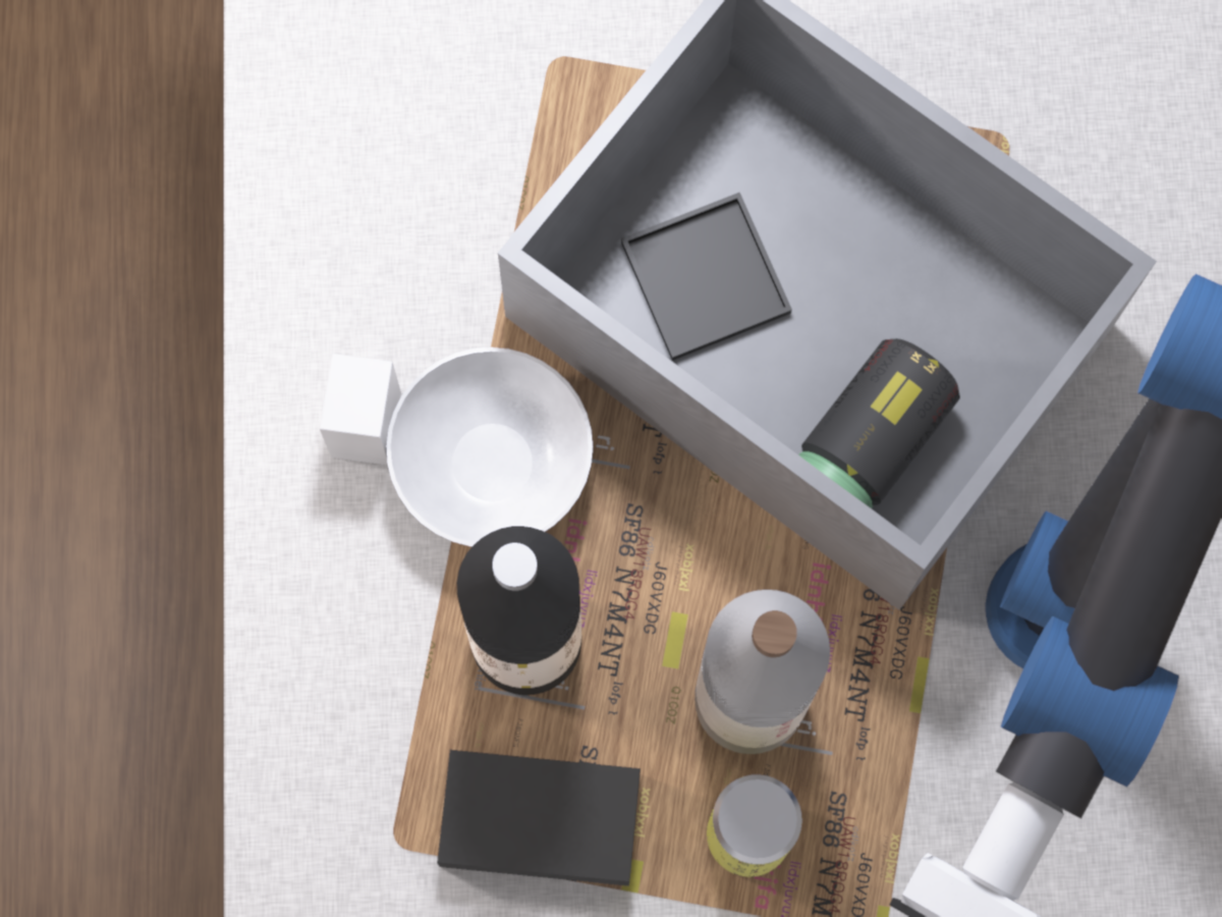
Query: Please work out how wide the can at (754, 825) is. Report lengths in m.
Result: 0.07
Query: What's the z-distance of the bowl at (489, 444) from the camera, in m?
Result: 2.16
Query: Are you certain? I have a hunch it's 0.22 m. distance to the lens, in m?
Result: 2.16
